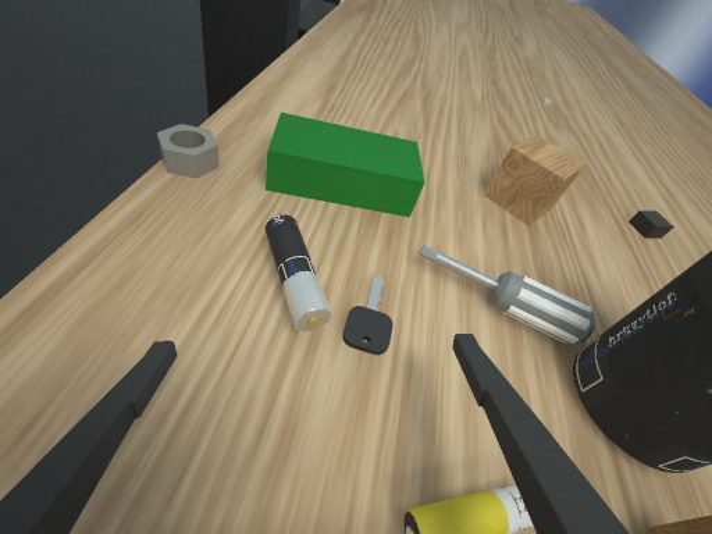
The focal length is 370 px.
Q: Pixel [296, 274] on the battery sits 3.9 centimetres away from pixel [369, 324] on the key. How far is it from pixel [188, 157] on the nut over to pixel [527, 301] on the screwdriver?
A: ~19 centimetres
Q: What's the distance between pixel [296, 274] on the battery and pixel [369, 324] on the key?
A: 3.9 centimetres
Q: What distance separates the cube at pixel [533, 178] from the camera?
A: ~23.6 centimetres
